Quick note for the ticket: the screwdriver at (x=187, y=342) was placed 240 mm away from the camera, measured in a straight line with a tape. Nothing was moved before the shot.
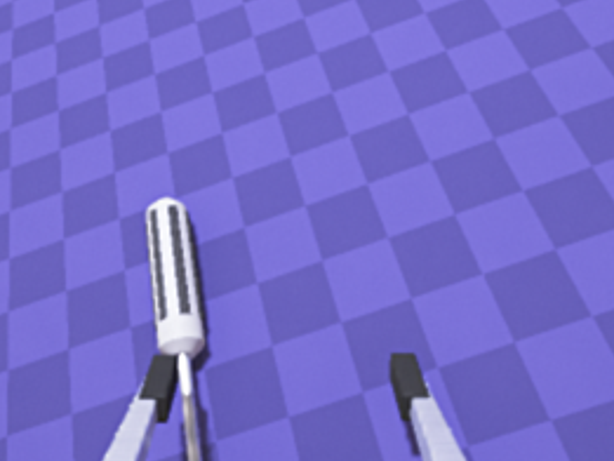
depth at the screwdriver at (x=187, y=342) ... 240 mm
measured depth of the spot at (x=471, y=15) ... 303 mm
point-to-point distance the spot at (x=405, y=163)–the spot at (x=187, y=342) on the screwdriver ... 113 mm
